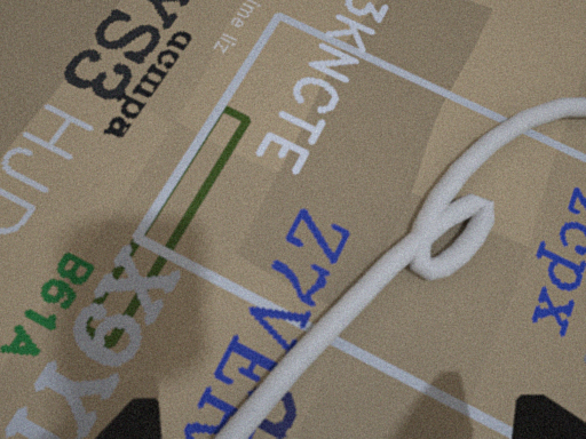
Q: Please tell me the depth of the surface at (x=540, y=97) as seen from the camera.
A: about 0.15 metres
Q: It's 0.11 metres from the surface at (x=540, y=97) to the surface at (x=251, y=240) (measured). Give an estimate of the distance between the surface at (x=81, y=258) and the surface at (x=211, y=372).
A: about 0.049 metres
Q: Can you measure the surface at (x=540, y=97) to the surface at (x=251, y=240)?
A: 0.11 metres
